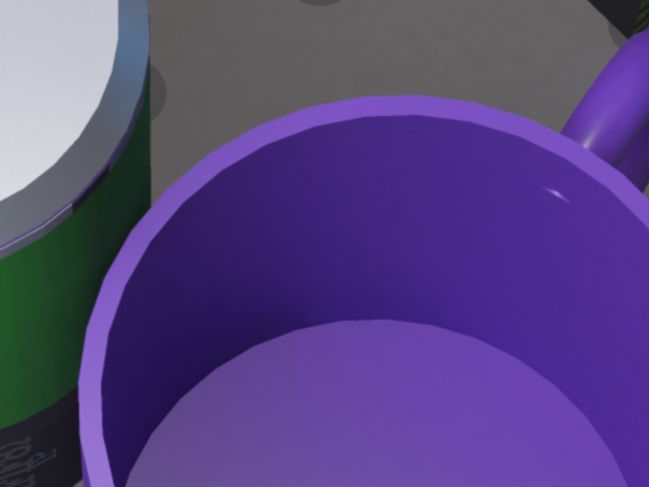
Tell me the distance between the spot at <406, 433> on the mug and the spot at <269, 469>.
The distance is about 22 millimetres.
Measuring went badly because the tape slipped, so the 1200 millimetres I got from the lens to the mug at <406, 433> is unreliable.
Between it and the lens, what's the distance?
Its depth is about 619 millimetres.
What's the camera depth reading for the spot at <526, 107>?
It's roughly 645 millimetres from the lens.
